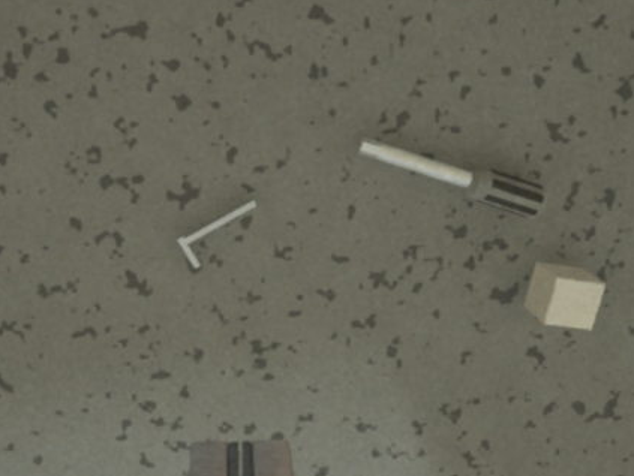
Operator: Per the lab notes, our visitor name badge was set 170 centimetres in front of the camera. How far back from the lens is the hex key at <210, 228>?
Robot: Seen from the camera, the hex key at <210, 228> lies at a depth of 38.5 centimetres.
